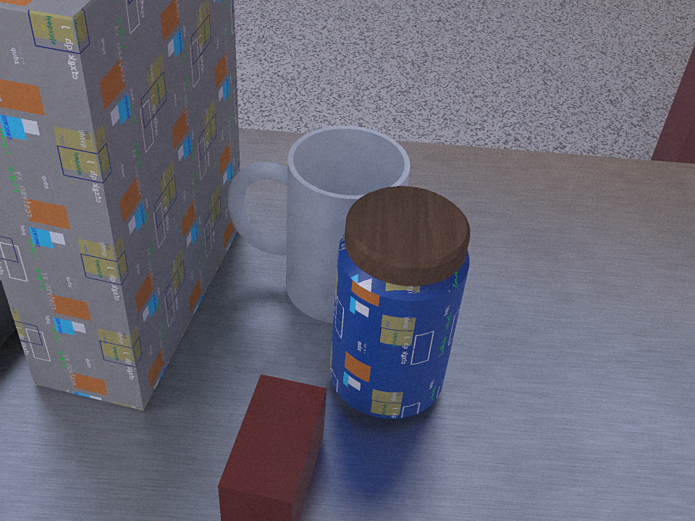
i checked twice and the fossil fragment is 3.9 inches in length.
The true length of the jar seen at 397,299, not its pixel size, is 4.8 inches.
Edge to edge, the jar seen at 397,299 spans 2.4 inches.
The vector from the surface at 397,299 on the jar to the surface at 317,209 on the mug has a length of 3.4 inches.
